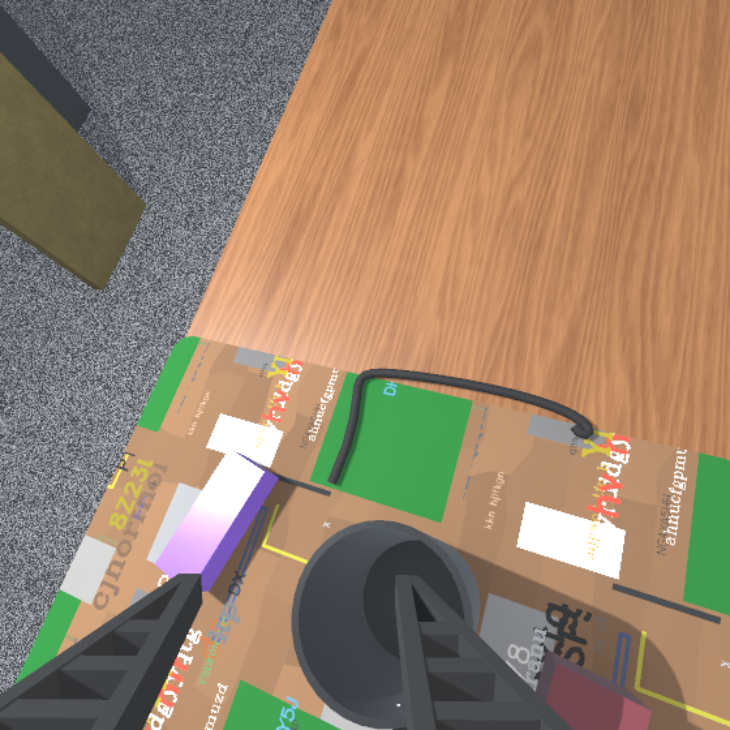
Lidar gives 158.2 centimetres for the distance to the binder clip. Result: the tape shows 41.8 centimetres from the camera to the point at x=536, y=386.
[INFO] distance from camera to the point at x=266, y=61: 264.8 centimetres
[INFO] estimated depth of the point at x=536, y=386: 41.8 centimetres
